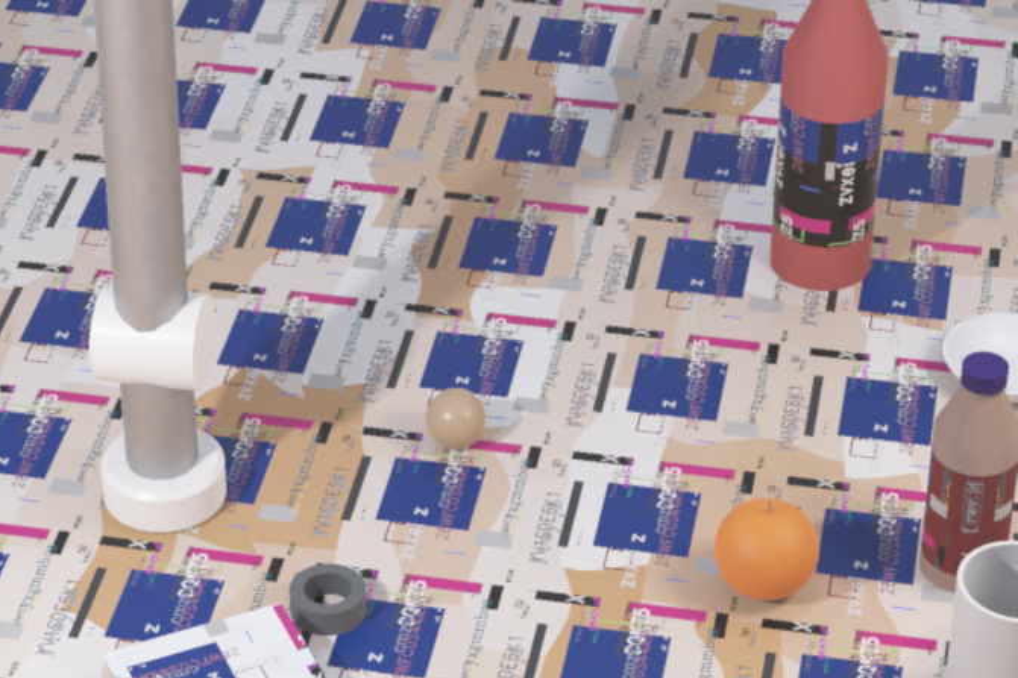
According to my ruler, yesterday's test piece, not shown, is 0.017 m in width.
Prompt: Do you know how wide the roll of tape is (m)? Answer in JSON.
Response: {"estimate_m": 0.05}

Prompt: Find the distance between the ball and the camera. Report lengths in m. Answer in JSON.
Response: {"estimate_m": 2.28}

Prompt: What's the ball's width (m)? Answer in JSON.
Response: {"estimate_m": 0.04}

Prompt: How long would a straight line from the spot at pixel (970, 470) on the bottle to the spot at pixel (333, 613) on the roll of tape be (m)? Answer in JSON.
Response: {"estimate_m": 0.42}

